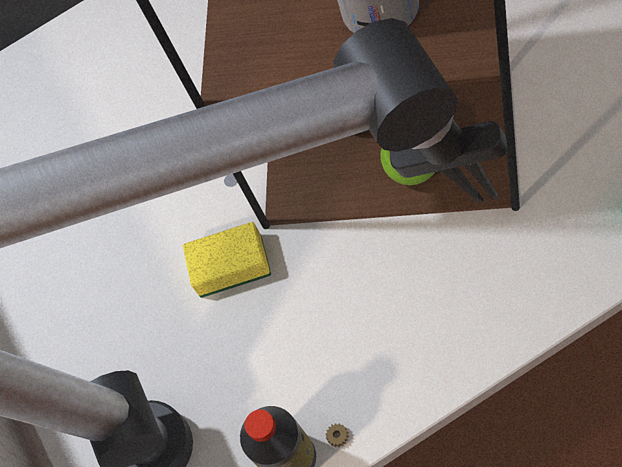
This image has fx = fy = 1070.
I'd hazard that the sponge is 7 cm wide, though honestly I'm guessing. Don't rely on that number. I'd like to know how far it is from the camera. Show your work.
Actual size ≈ 6.9 cm
Edge pixels: (217, 233), (234, 287)
Size in pixels = √((234 − 217)² + (287 − 233)²) = 57 px
Distance = focal length × actual size ÷ size in pixels = 1070 × 6.9 ÷ 57 = 129.5 cm
